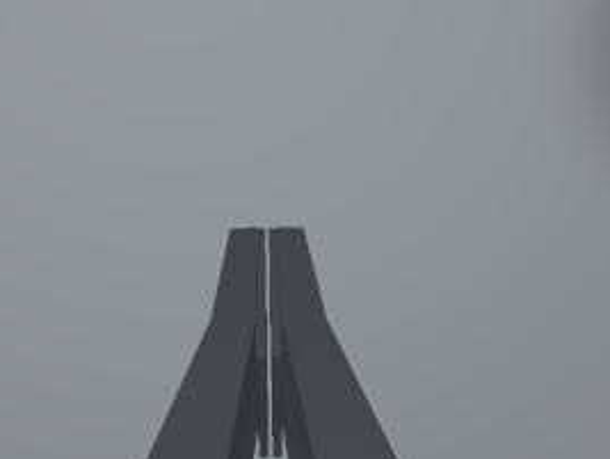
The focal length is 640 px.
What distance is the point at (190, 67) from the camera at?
316 mm.
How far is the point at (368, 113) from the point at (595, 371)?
211 mm.
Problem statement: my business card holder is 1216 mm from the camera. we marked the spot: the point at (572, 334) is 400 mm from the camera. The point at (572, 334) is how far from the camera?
400 mm.
